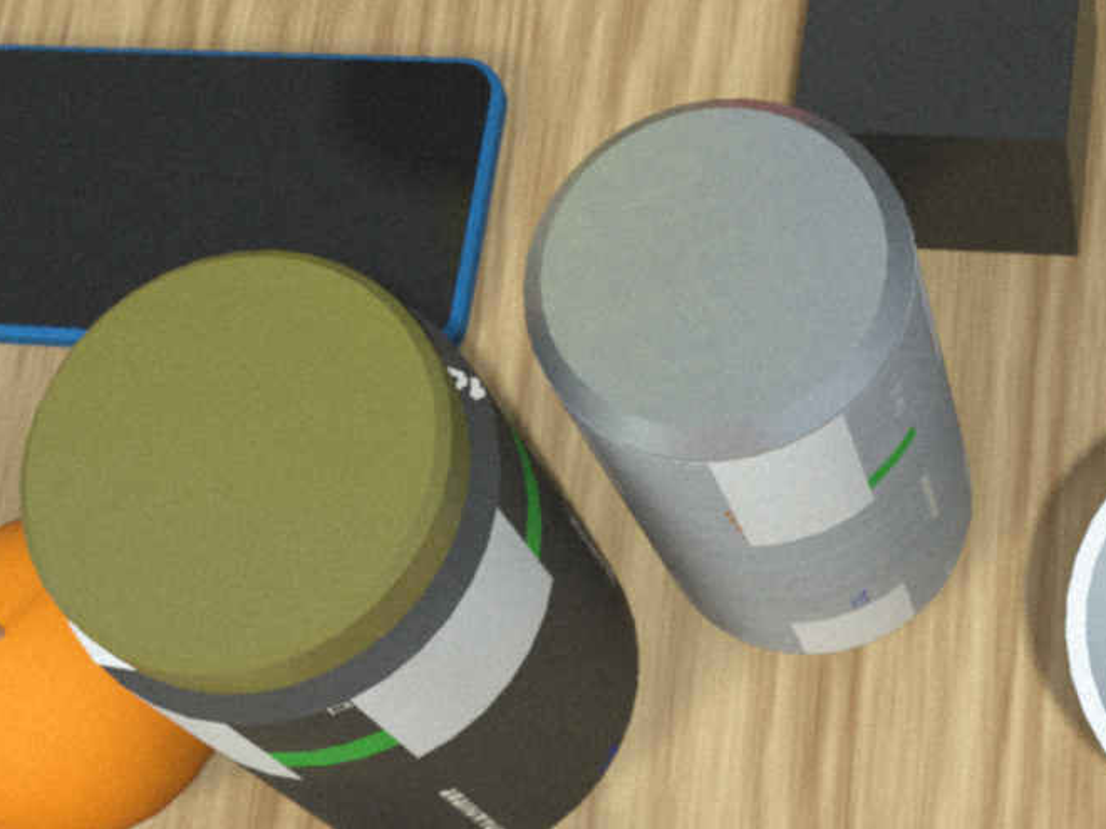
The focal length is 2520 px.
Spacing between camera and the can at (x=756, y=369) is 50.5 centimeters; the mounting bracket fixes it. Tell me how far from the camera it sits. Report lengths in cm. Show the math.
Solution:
Distance from the camera = 50.5 cm, as given
So the depth is 50.5 cm.
